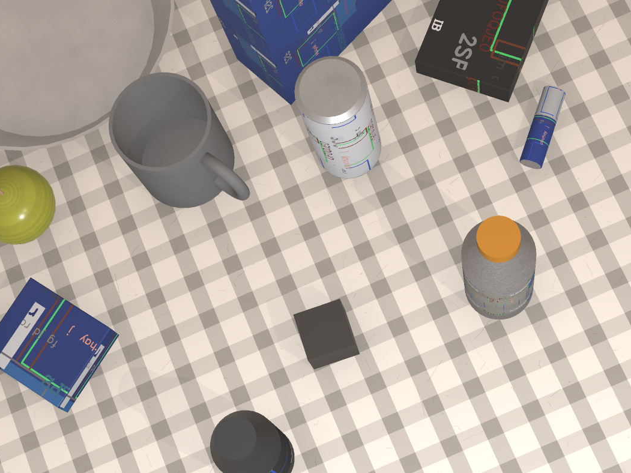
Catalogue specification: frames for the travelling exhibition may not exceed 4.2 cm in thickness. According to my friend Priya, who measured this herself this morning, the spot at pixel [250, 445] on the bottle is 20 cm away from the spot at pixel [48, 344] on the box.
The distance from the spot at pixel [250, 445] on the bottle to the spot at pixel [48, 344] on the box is 20 cm.
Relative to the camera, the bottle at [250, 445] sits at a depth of 86.4 cm.
